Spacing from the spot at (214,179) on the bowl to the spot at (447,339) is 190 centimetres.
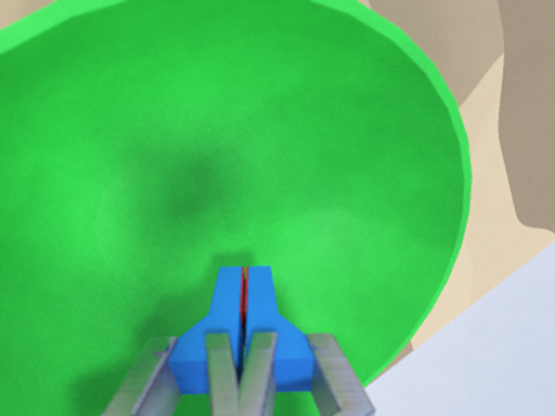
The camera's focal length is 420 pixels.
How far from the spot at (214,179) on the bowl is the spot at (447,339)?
190 centimetres
